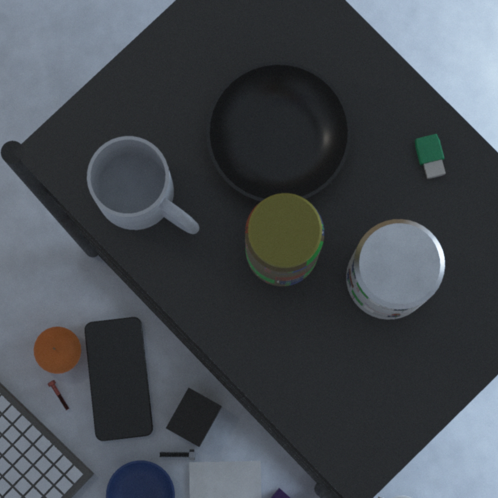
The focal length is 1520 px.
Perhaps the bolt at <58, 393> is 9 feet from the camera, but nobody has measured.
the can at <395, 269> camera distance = 4 feet
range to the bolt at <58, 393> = 7 feet
